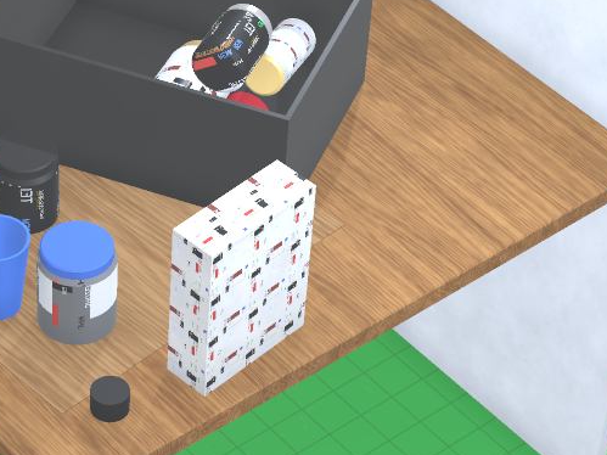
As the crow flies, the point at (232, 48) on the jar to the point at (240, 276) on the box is 0.3 m.
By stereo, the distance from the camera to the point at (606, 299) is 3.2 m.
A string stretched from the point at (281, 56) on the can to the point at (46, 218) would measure 0.3 m.
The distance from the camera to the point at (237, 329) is 2.7 m.
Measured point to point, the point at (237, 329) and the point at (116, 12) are 0.6 m apart.
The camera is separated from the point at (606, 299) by 3.2 m.
